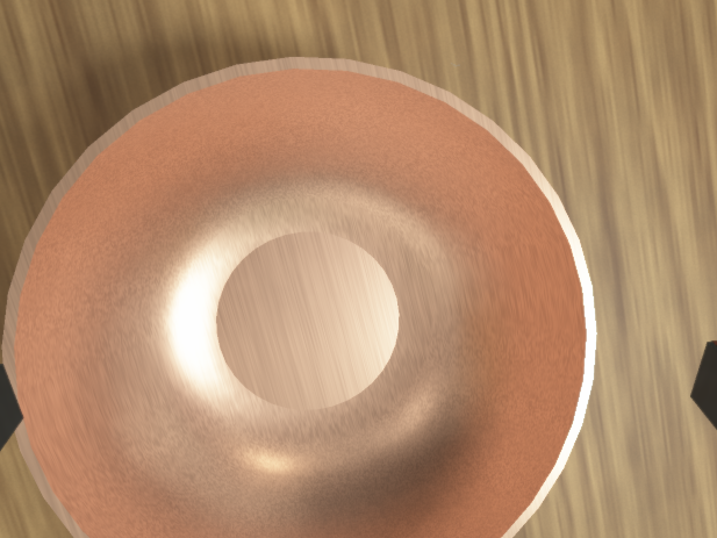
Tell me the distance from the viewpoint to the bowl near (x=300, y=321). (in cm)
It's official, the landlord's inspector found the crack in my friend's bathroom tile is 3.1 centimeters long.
21.5 centimeters.
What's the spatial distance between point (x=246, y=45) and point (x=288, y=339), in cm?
I get 10.5 centimeters.
